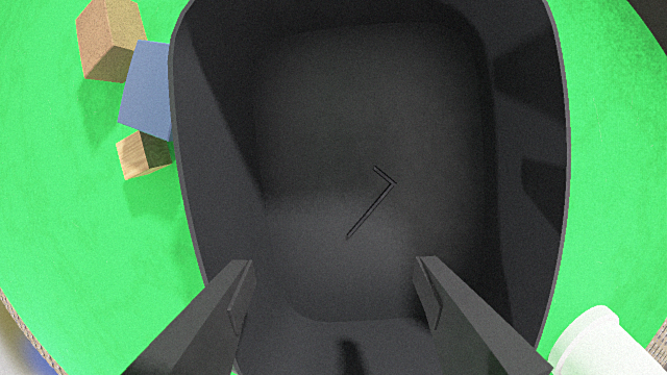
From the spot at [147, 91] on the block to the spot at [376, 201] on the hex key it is 150 millimeters.
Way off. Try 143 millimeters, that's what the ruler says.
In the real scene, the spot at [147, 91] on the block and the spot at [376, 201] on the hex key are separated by 143 millimeters, point to point.
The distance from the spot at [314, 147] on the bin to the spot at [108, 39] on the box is 154 millimeters.
